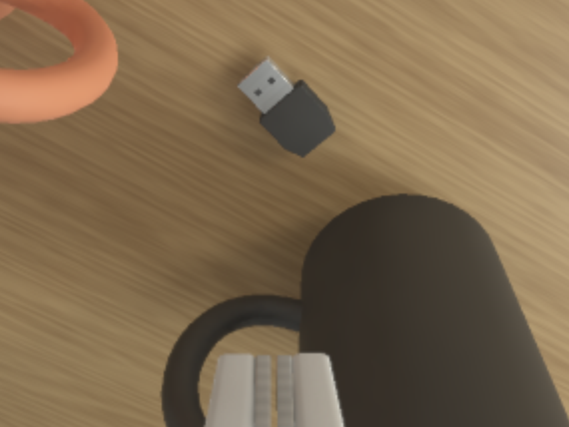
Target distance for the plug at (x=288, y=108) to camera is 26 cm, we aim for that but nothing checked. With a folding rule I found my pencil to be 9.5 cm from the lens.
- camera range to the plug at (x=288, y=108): 21.4 cm
